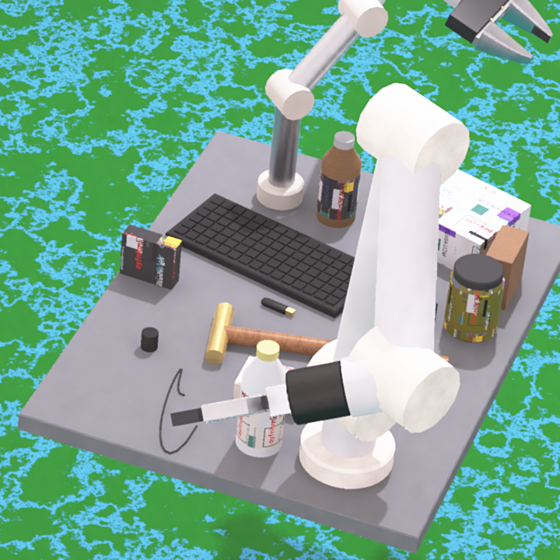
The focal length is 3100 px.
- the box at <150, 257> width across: 9 cm.
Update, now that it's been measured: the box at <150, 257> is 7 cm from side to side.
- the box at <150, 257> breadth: 7 cm.
